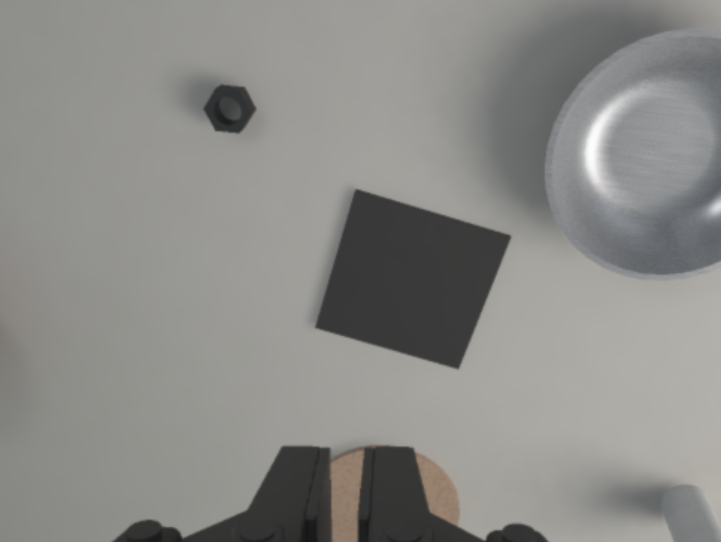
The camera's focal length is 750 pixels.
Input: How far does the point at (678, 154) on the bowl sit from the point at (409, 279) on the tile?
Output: around 138 mm
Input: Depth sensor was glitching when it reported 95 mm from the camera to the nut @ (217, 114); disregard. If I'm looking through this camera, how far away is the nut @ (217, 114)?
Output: around 342 mm
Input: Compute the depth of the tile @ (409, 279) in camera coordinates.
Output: around 372 mm
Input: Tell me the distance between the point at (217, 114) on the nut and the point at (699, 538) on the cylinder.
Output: around 318 mm
